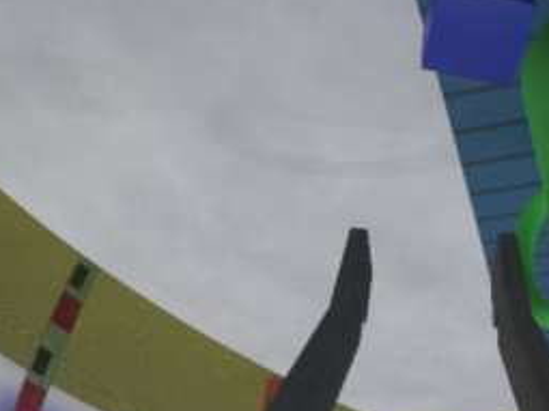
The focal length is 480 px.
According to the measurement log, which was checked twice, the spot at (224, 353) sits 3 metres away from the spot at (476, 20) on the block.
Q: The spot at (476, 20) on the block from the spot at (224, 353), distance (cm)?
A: It comes to 300 centimeters.
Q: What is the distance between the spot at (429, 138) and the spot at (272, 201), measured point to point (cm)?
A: I get 12.3 centimeters.
